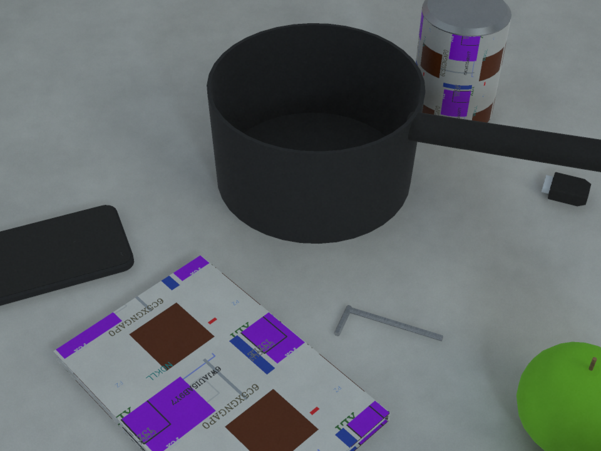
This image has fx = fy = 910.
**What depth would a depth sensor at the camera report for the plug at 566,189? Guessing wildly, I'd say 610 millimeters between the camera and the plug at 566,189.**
Around 743 millimeters.

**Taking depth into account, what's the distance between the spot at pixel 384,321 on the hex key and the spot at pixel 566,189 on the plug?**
The distance is about 204 millimeters.

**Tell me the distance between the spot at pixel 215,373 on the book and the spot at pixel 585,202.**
Around 339 millimeters, point to point.

